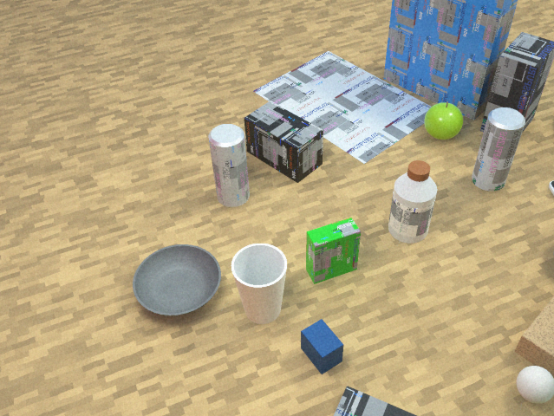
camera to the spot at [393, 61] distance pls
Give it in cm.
115.8 cm.
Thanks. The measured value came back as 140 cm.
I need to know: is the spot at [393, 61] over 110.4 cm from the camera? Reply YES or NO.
YES.
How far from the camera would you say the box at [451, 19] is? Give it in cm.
123 cm.
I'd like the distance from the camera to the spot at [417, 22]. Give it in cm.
129.3 cm.
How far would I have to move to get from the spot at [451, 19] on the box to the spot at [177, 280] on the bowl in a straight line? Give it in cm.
75.9 cm.
